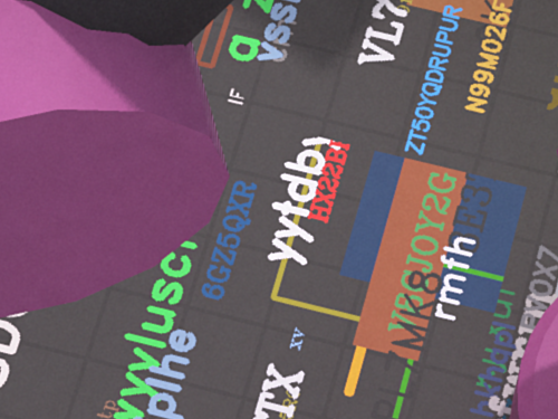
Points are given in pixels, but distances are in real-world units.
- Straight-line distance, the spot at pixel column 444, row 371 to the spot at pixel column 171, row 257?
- 8.9 centimetres.
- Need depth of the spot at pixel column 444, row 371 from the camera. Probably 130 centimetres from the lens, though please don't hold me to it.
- 83.1 centimetres.
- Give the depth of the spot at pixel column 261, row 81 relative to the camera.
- 87.5 centimetres.
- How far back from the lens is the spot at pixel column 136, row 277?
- 84.4 centimetres.
